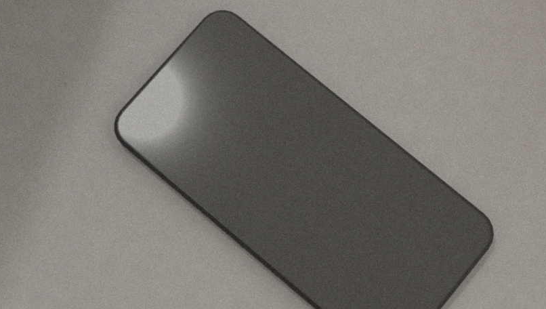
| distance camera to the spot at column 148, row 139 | 37 cm. |
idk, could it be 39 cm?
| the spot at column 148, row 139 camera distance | 37 cm. |
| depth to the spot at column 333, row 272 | 36 cm. |
